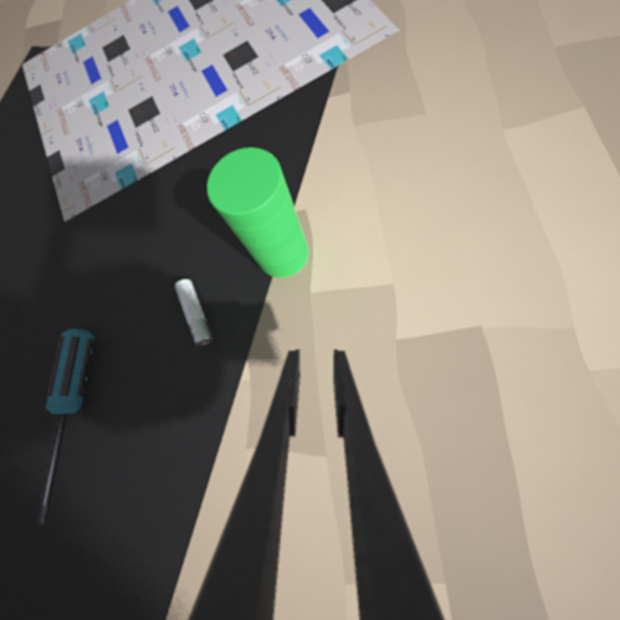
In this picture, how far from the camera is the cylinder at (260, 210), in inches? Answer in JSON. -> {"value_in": 5.1}
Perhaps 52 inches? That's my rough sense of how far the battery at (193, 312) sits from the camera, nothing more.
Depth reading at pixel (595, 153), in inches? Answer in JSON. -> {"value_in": 7.4}
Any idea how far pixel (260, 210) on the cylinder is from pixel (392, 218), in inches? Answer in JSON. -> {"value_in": 4}
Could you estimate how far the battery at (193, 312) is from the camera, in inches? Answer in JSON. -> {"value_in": 7.5}
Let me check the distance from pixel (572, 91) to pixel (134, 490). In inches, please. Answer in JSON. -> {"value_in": 14.3}
